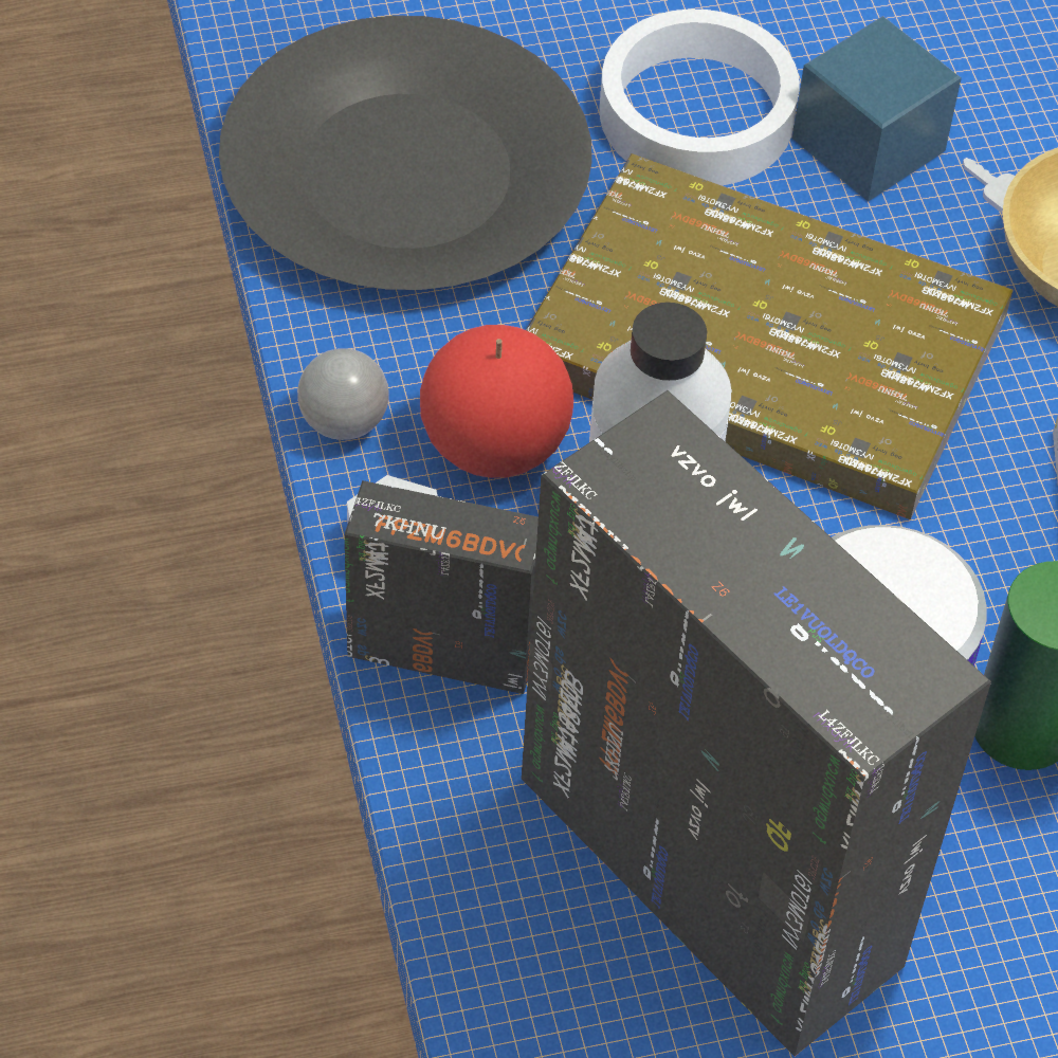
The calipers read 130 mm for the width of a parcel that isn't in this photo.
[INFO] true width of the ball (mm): 39
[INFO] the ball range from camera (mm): 1252
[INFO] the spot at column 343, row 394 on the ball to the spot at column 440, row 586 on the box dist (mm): 132
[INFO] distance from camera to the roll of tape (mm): 1419
